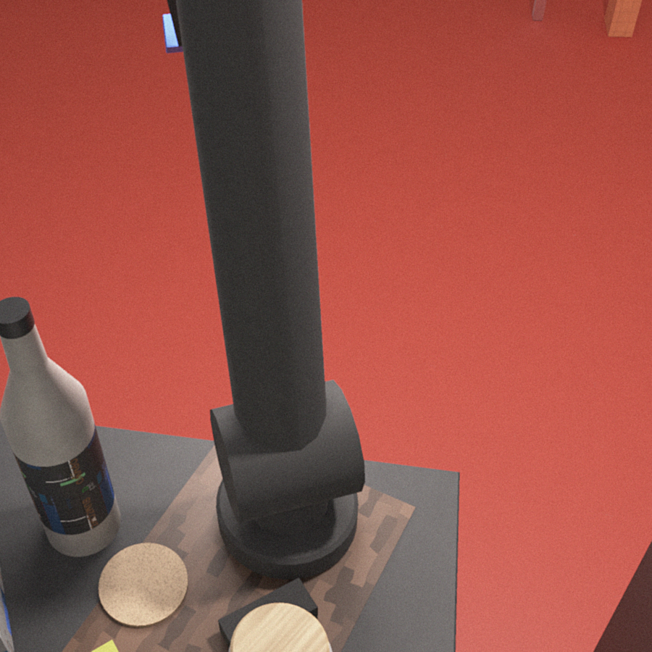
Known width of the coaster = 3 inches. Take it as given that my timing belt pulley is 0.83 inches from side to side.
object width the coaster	3 inches
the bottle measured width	3 inches
